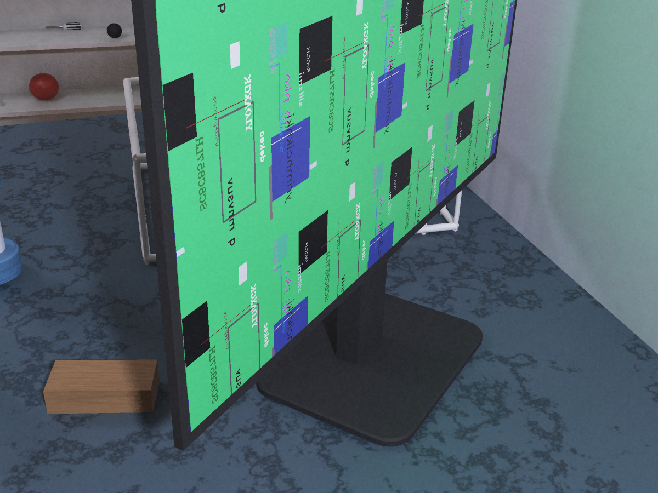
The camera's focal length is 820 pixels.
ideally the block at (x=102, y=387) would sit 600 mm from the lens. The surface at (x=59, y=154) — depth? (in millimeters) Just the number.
1303
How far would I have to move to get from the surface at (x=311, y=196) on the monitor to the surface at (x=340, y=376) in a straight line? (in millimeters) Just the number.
256
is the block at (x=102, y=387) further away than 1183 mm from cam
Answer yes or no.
No
